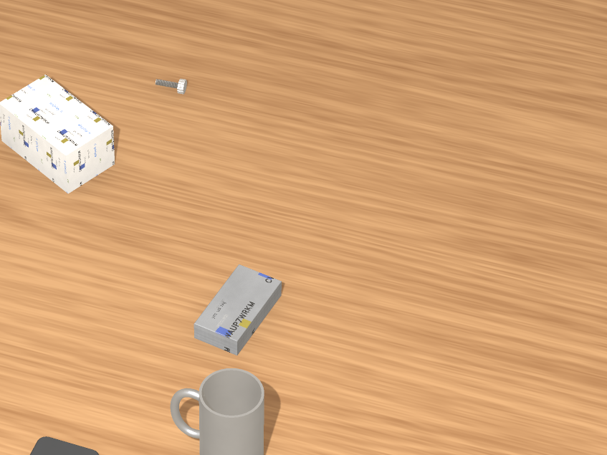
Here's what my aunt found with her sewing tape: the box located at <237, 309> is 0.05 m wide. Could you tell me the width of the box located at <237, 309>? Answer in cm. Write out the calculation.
Actual size = 5.0 cm (as stated)
There's nothing to calculate: the width is 5.0 cm.
